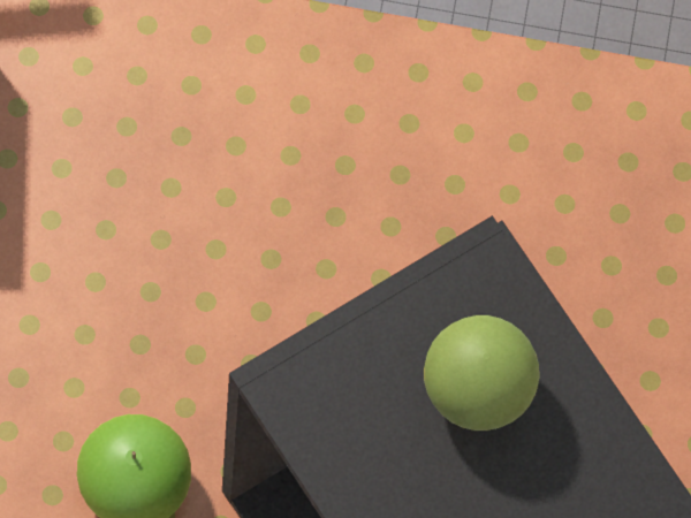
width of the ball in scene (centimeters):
7
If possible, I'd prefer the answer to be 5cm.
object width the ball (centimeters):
7
